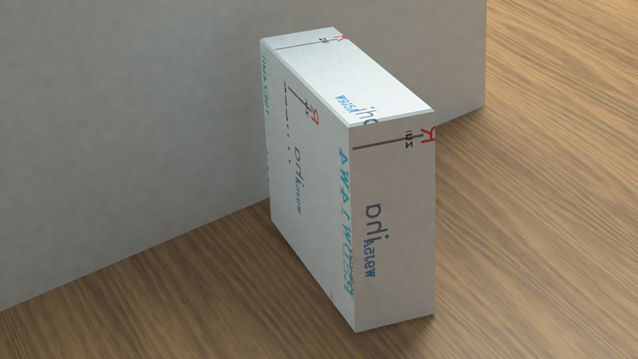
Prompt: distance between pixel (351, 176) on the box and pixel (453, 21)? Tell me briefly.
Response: They're about 17.3 cm apart.

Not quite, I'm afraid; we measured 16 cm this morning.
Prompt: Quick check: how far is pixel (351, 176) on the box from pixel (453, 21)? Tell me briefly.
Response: You said it's 16 cm.

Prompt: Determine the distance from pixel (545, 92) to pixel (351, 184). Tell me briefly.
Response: Straight line: 20.3 cm.

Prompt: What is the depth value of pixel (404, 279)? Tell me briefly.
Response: 36.9 cm from the camera.

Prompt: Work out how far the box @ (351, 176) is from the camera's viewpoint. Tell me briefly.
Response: 34.9 cm from the camera.

